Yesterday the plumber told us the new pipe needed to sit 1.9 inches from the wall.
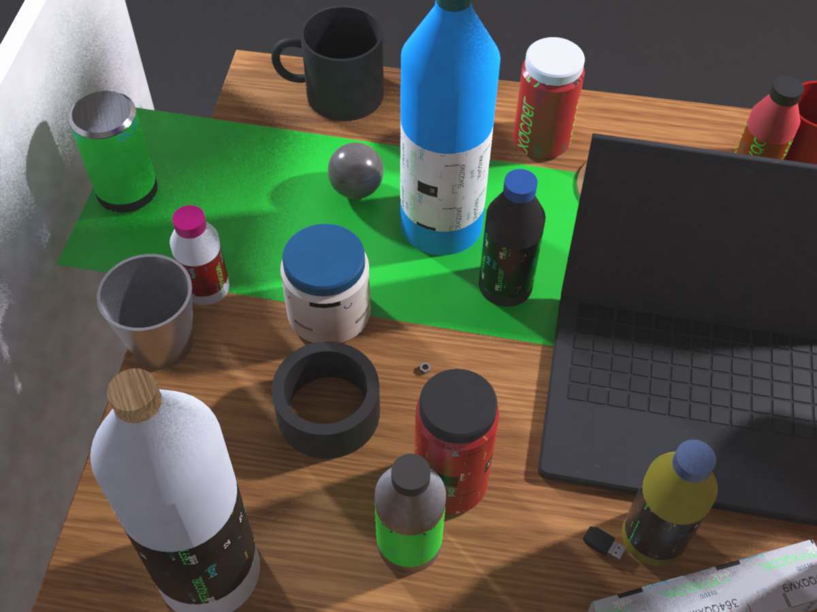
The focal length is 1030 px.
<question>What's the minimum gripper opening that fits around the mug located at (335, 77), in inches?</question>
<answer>4.8 inches.</answer>
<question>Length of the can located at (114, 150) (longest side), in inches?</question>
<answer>5.1 inches.</answer>
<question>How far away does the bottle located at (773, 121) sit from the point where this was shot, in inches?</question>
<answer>41.1 inches.</answer>
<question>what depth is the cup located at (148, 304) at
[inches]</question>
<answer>39.9 inches.</answer>
